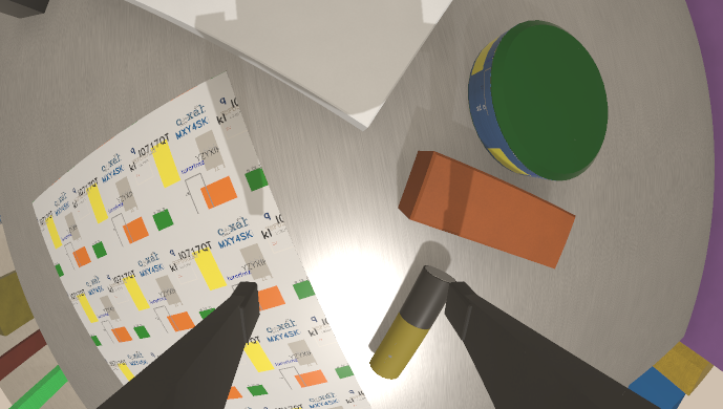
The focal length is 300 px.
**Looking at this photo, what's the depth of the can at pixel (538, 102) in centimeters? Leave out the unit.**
12

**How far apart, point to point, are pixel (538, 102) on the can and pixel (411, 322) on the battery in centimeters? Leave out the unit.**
13

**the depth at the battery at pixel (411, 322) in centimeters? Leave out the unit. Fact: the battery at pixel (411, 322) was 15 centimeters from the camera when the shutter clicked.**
15

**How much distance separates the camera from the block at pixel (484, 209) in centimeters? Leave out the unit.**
13

